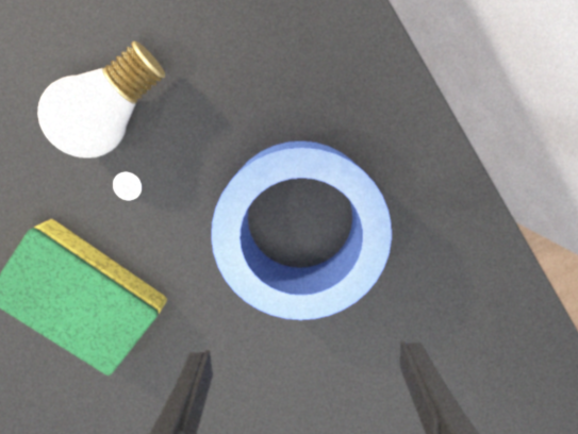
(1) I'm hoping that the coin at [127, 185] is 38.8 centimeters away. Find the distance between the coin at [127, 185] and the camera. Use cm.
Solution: 30.1 centimeters
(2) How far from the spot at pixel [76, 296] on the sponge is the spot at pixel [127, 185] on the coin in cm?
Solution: 8.5 centimeters
